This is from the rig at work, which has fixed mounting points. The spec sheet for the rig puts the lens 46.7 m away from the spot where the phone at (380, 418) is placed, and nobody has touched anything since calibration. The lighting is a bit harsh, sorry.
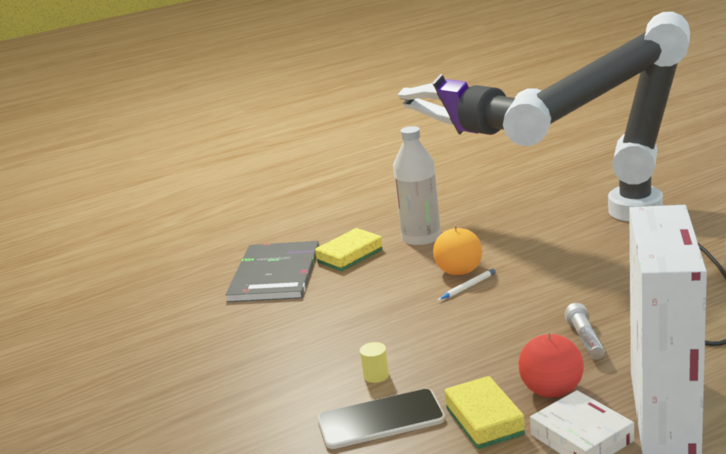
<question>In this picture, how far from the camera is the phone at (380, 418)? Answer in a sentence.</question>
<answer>I think there's been a mix-up: it looks like 46.7 in, not 46.7 m.</answer>
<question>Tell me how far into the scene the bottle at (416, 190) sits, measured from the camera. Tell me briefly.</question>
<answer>Roughly 62.4 in from the viewpoint.</answer>
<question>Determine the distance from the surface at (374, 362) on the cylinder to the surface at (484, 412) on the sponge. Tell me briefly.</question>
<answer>About 7 in, straight-line.</answer>
